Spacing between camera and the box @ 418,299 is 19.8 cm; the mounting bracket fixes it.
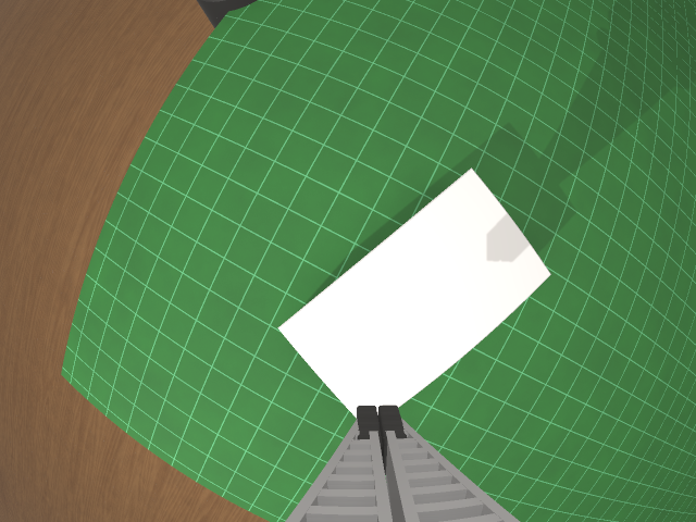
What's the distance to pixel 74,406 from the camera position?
about 108.4 cm
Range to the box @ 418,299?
19.8 cm
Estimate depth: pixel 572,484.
about 23.9 cm
